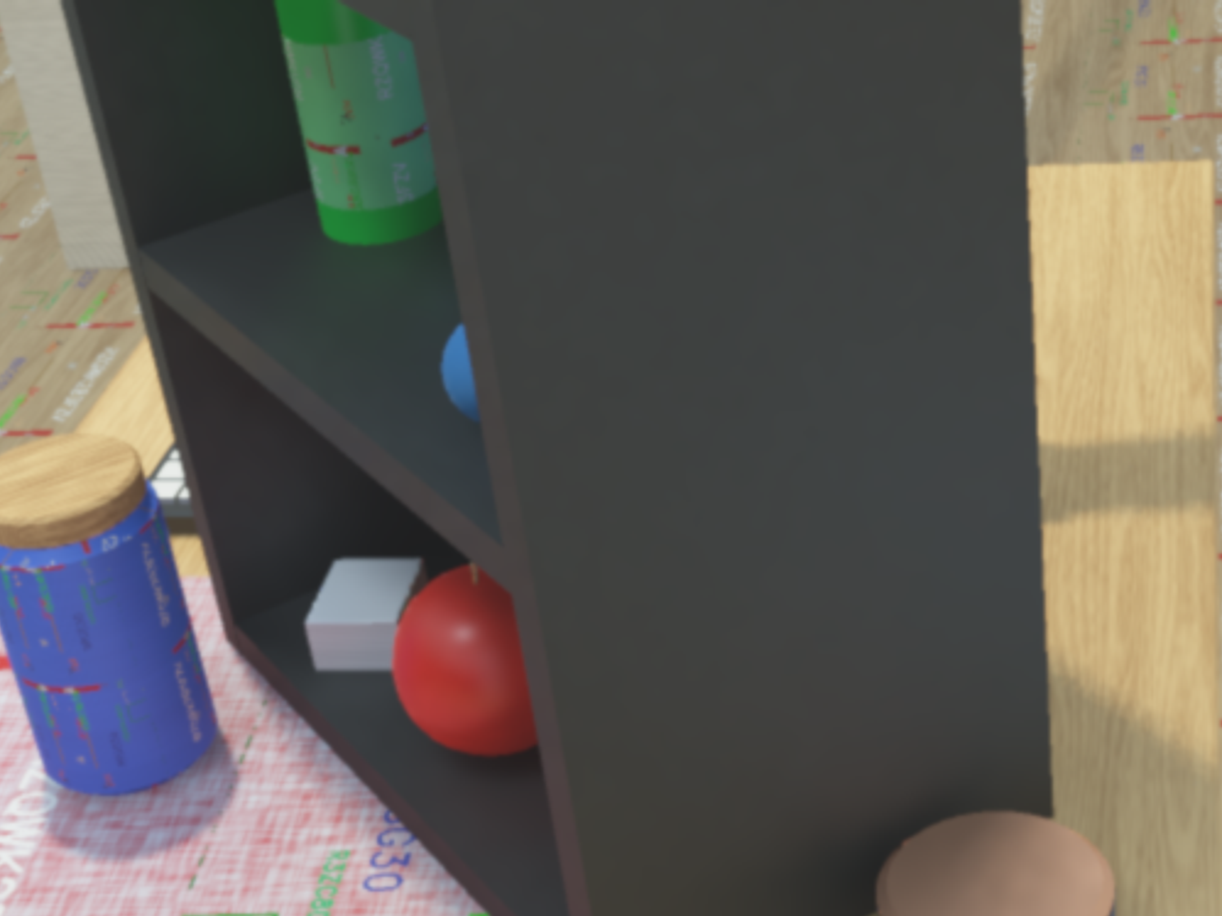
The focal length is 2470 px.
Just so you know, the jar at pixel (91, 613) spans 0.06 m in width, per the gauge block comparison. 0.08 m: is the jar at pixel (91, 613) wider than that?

nope

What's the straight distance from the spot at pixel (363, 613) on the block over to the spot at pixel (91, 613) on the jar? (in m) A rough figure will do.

0.1

